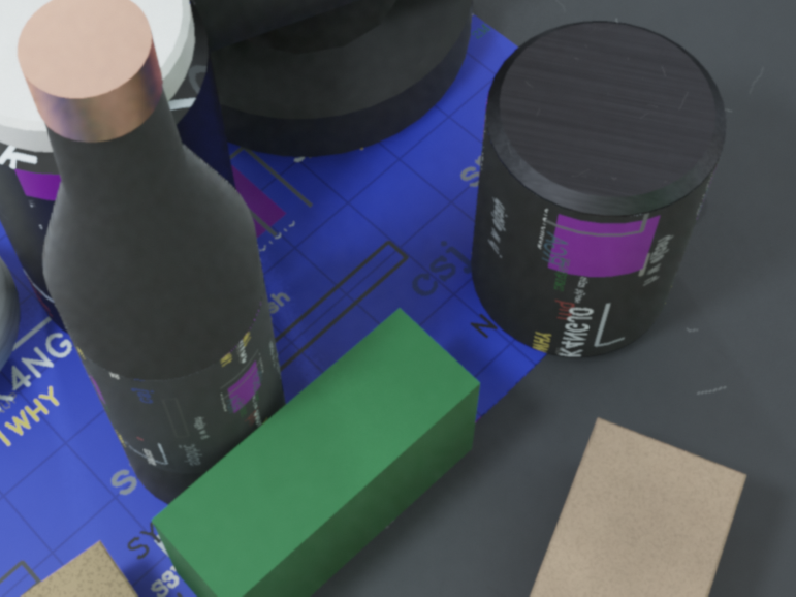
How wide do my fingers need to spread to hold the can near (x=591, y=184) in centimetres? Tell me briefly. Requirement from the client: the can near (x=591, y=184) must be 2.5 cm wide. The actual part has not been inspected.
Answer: I'd estimate 7.2 cm.
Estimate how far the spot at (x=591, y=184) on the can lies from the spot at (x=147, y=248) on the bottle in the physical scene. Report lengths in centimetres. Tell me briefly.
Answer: ~14.6 cm
